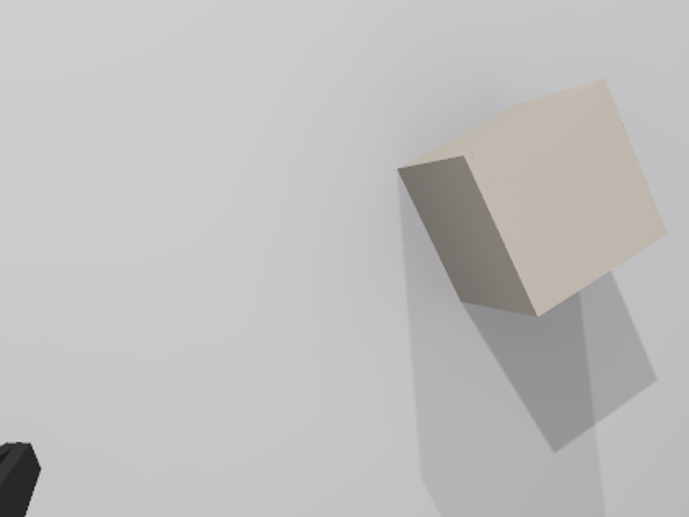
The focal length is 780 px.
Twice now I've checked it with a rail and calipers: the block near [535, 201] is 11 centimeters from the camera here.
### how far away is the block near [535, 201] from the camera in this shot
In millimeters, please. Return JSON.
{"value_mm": 110}

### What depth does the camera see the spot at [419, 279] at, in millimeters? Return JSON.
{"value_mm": 133}

